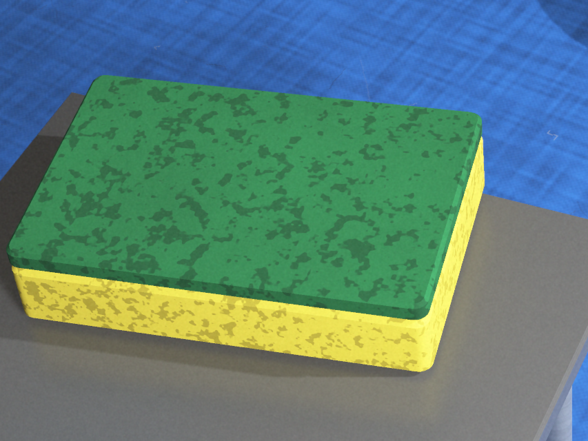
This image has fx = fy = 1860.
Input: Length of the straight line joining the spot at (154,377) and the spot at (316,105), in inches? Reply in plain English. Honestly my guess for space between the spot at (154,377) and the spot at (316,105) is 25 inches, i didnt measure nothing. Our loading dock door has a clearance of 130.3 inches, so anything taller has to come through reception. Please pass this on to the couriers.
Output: ~3.5 inches
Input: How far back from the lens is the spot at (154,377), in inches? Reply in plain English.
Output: Roughly 18.7 inches.
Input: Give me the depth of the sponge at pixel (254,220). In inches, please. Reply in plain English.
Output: Looks like 18.7 inches.
